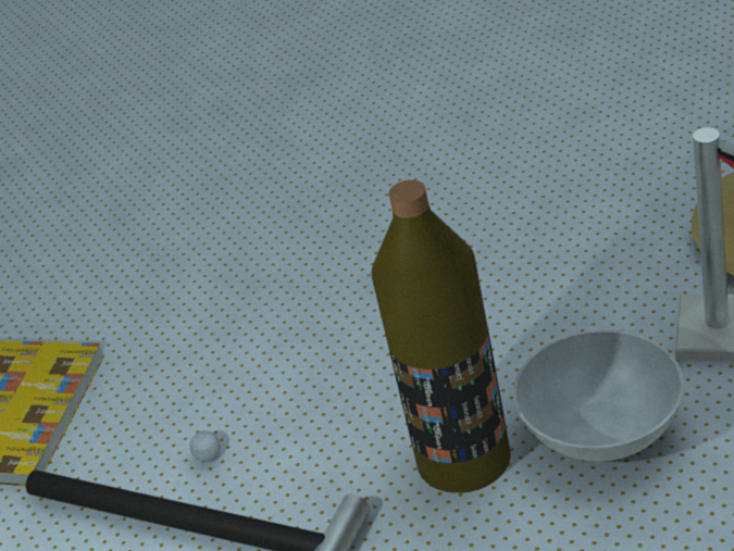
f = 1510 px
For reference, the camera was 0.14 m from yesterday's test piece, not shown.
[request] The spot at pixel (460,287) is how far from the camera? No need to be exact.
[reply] 1.2 m
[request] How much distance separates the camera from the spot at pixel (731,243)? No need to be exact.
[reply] 1.6 m
